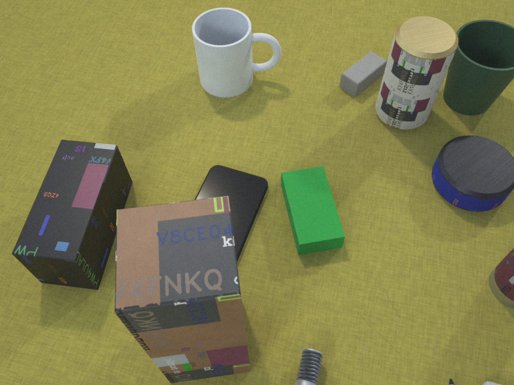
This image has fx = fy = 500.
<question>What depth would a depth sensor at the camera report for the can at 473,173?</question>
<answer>21 inches.</answer>
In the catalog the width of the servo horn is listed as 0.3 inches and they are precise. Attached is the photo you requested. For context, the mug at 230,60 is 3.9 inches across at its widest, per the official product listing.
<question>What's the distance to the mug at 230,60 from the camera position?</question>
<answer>22.6 inches.</answer>
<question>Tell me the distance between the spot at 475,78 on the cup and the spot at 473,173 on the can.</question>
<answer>4.3 inches.</answer>
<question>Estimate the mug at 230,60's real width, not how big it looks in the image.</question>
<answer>3.9 inches.</answer>
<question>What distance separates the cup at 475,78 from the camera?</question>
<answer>21.4 inches.</answer>
